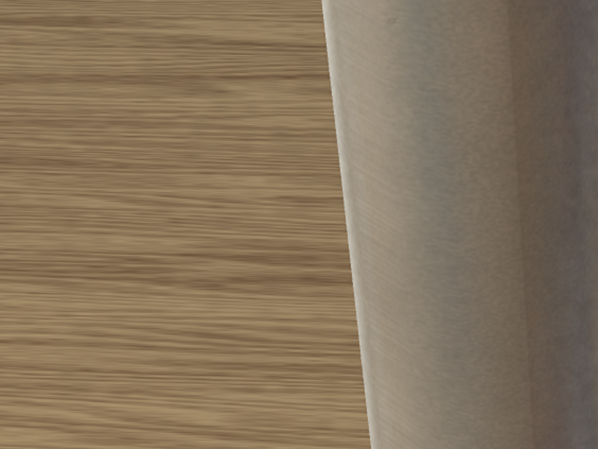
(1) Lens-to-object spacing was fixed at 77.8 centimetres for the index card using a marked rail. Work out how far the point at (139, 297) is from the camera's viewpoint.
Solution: 210.4 centimetres
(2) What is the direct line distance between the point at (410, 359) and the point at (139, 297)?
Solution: 165.3 centimetres
